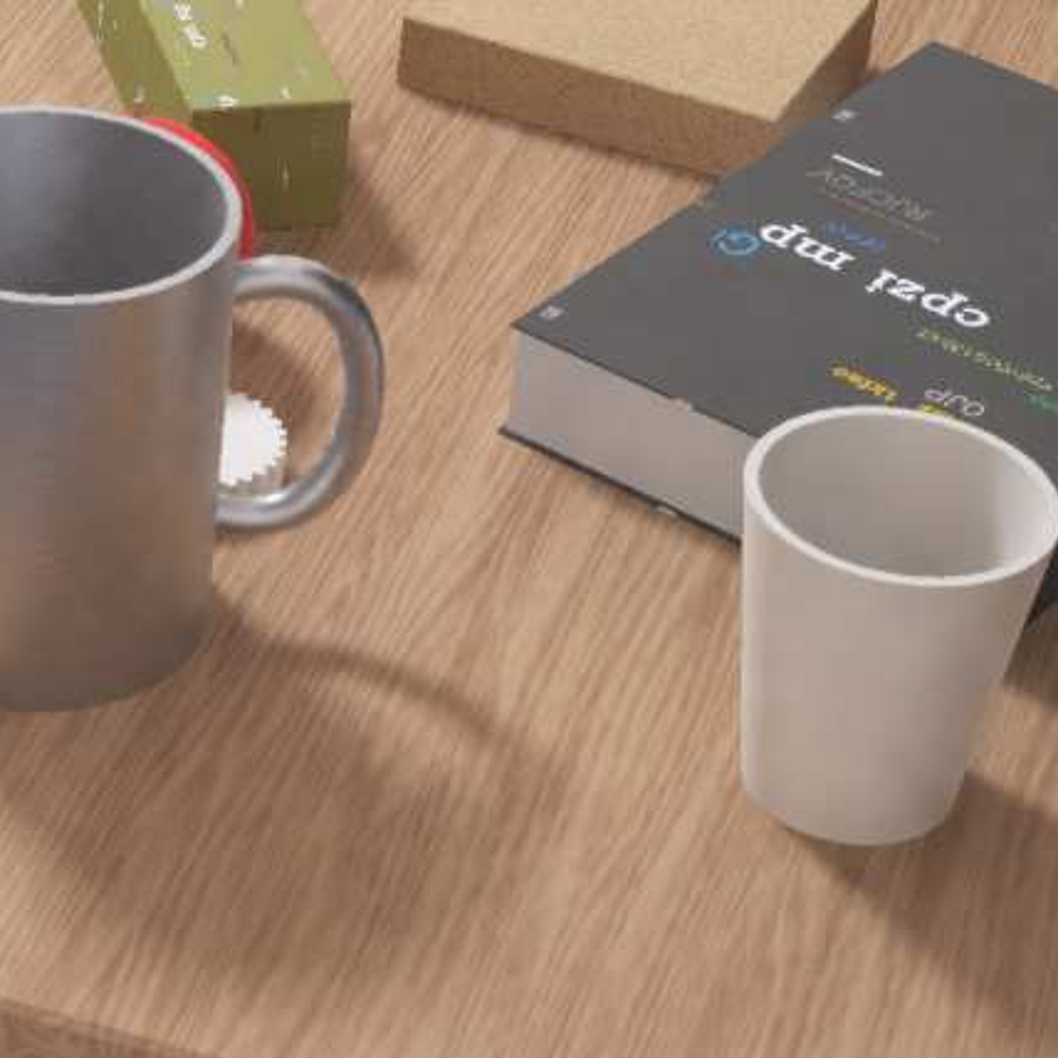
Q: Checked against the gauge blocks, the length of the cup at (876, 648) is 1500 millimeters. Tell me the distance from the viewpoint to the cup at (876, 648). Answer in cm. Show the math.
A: 1500 millimeters can't be right, so I'll go by the picture.
True size: about 9.6 cm
Endpoints: (896, 842), (905, 412)
Size in pixels = sqrt((905 - 896)^2 + (842 - 412)^2) = 430 px
Focal length: about 4300 px
Depth = focal length * true size / size in pixels = 4300 * 9.6 / 430 = 96.0 cm
